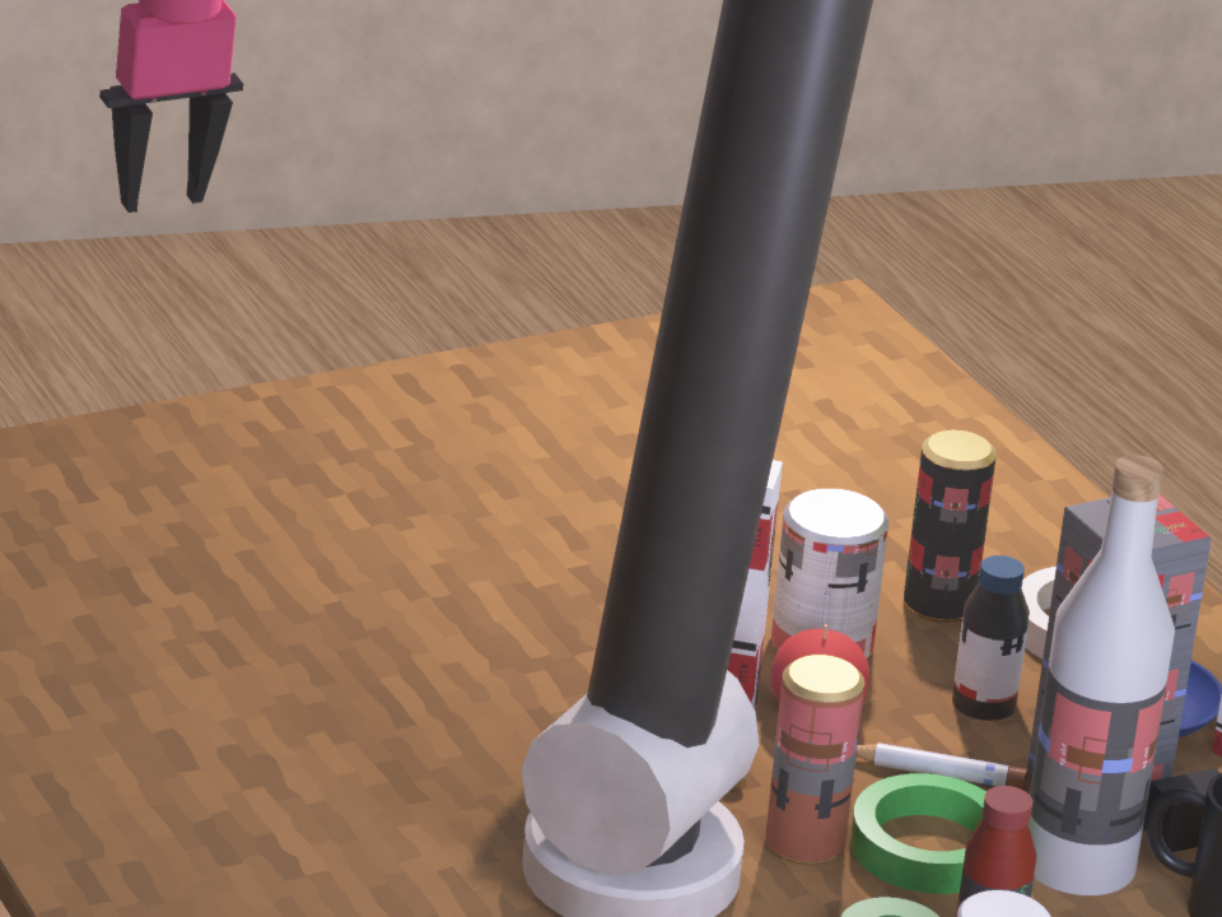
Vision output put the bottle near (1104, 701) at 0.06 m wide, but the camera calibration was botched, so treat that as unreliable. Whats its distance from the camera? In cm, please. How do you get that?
Physical span ≈ 7.4 cm
Edge pixels: (1049, 665), (1165, 684)
Span in pixels = √((1165 − 1049)² + (684 − 665)²) = 118 px
Focal length ≈ 4080 px
Distance from the camera = focal length × physical span / span in pixels = 4080 × 7.4 / 118 = 255.9 cm
